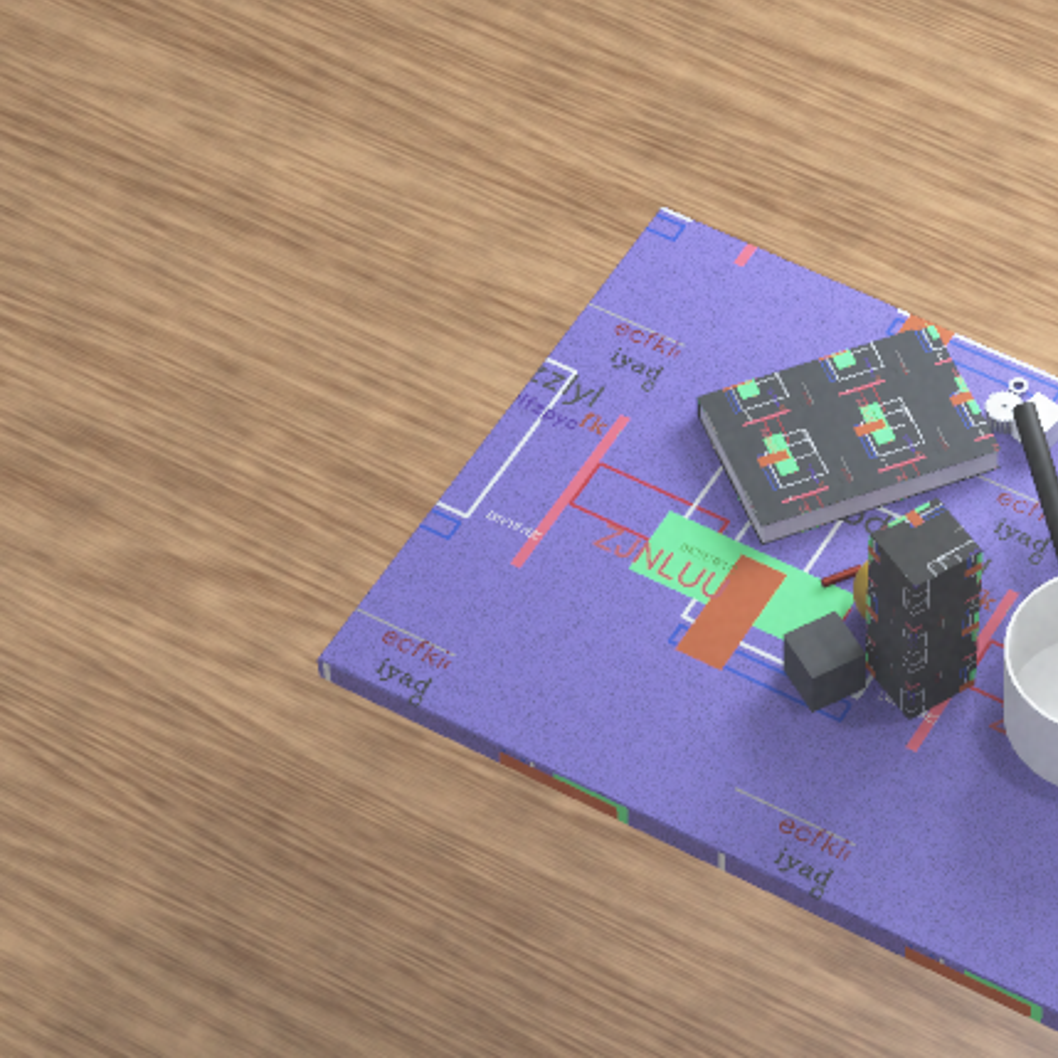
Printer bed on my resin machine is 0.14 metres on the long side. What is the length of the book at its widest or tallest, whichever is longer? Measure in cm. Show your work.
Depth ~ 396.8 cm
Edges: (727, 472), (971, 393)
Apparent size = sqrt((971 - 727)**2 + (472 - 393)**2) = 256 px
Focal length ~ 4480 px
Physical size = depth * apparent size / focal length = 396.8 * 256 / 4480 = 22.7 cm
